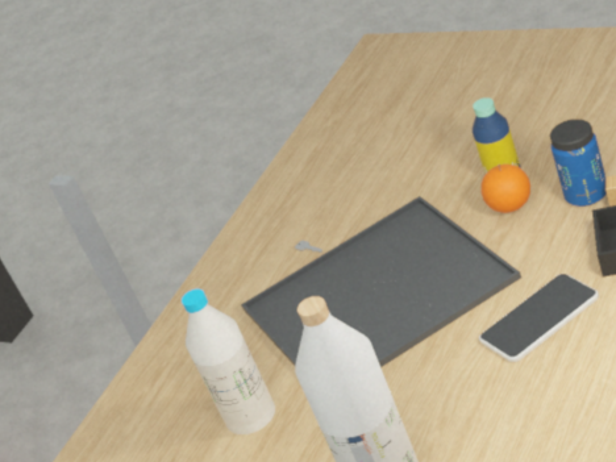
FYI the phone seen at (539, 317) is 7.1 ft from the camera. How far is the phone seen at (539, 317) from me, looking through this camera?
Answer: 7.1 ft
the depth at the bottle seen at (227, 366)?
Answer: 6.9 ft
